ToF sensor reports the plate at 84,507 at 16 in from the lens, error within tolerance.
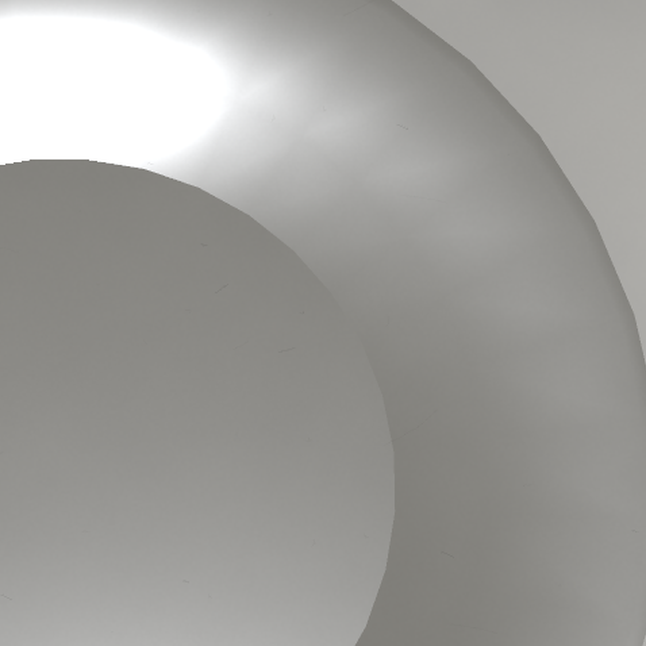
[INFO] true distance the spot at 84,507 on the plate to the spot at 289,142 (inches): 3.3
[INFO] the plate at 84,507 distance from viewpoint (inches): 16
